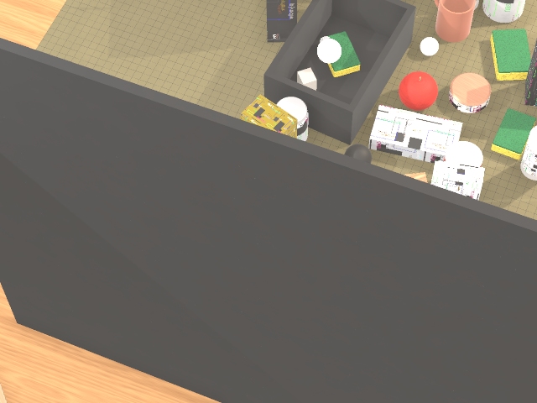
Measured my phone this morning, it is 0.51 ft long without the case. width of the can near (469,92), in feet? 0.3 ft
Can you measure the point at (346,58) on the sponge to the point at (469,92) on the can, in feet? 0.9 ft
